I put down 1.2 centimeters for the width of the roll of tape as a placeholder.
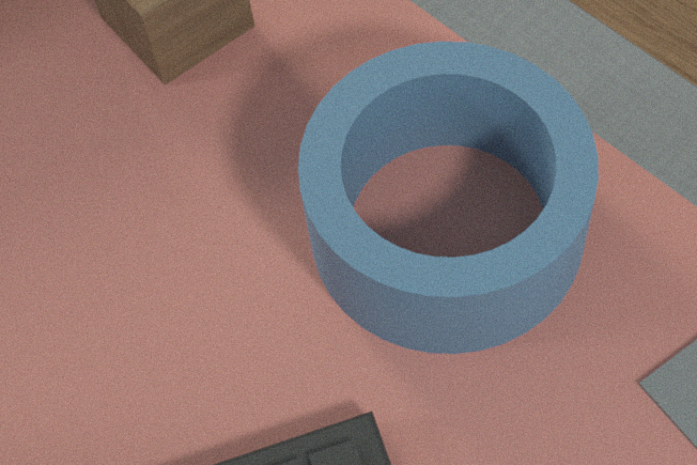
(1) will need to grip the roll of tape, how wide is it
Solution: 10.3 centimeters
